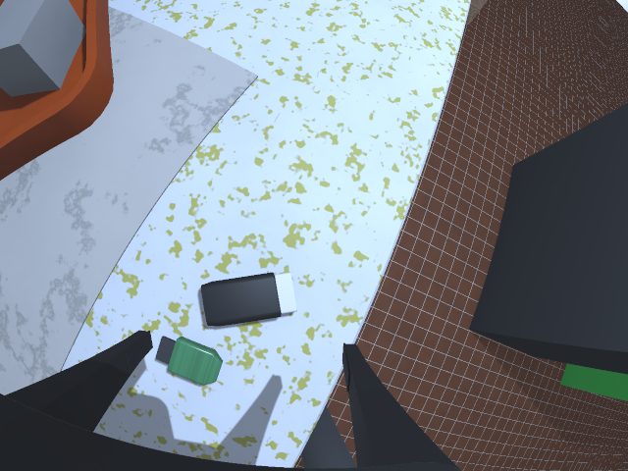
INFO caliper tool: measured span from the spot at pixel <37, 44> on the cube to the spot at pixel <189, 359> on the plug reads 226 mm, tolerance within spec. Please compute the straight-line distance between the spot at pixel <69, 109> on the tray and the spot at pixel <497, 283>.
approx. 1147 mm
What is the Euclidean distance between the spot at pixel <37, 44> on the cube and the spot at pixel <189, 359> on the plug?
226 mm
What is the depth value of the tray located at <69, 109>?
approx. 149 mm
